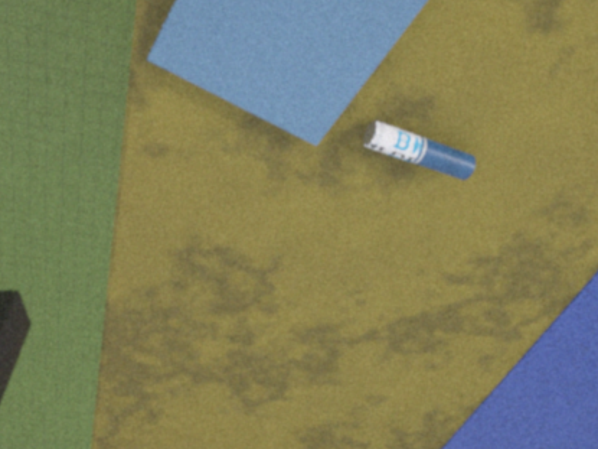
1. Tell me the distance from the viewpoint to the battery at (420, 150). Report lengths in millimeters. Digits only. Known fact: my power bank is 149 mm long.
223
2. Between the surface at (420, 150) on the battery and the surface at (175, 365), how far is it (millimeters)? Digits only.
183
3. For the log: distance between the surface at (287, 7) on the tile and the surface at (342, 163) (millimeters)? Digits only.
70
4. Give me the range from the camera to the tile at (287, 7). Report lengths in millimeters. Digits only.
188
